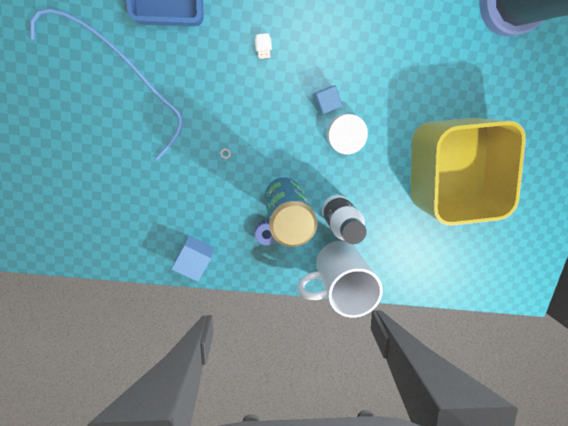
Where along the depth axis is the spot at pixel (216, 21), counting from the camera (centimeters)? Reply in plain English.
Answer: Looks like 46.8 cm.
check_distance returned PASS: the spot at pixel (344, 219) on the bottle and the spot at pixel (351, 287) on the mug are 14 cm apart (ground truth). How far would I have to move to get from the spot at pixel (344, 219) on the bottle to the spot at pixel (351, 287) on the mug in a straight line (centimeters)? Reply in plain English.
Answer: Straight line: 14 cm.
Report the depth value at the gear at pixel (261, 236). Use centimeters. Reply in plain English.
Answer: It's 53.2 cm away.
